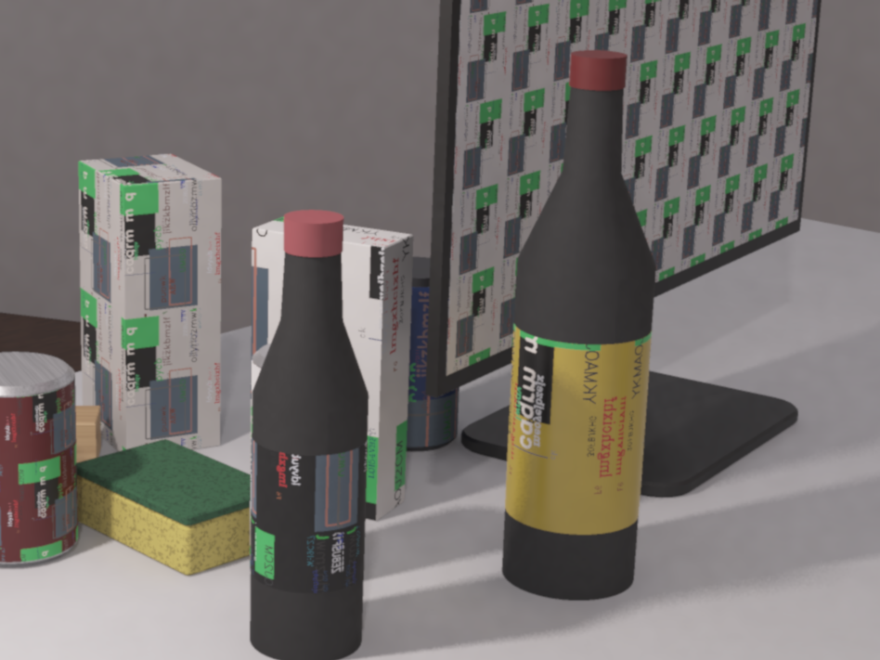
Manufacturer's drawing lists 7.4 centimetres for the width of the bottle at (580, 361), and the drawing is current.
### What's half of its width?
3.7 centimetres.

